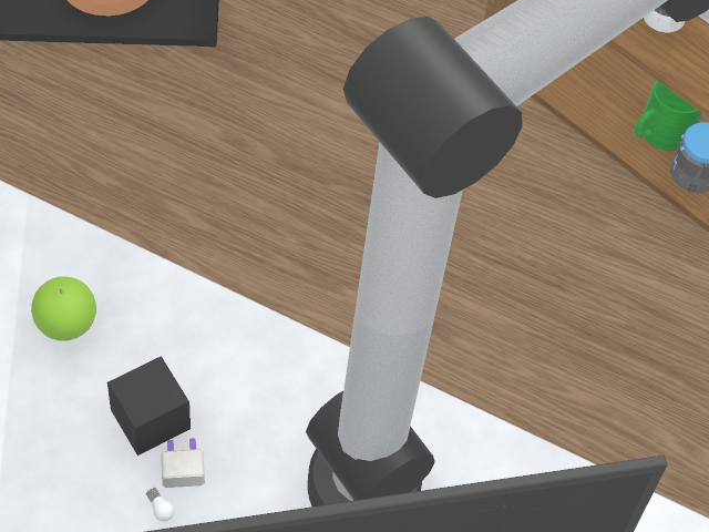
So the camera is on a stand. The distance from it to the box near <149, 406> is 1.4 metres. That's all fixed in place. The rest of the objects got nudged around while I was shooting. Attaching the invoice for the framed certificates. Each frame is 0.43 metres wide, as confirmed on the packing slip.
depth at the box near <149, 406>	1.4 metres
